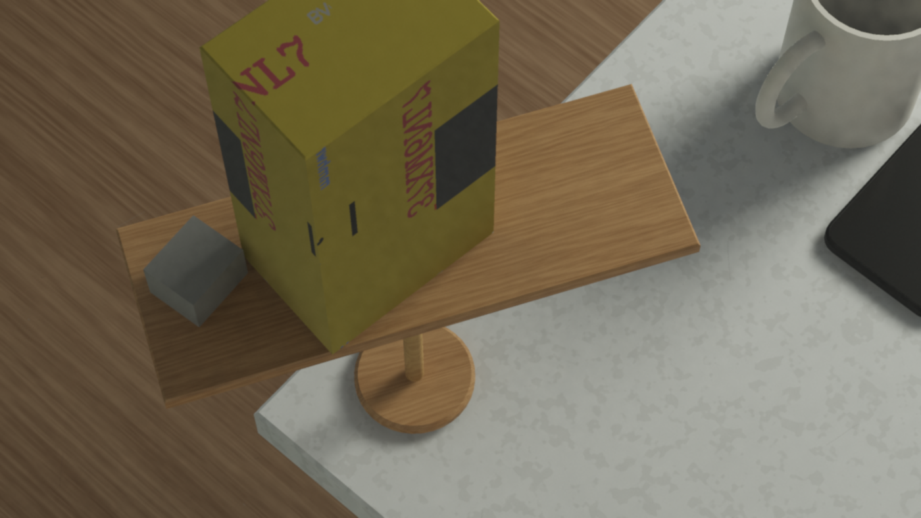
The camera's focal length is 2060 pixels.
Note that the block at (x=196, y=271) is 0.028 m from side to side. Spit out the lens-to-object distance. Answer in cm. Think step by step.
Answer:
Actual span ≈ 2.8 cm (your figure)
Opposite edges: (166, 244), (226, 297)
Span in pixels = √((226 − 166)² + (297 − 244)²) = 80 px
Depth = focal length × actual span ÷ span in pixels = 2060 × 2.8 ÷ 80 = 72.1 cm
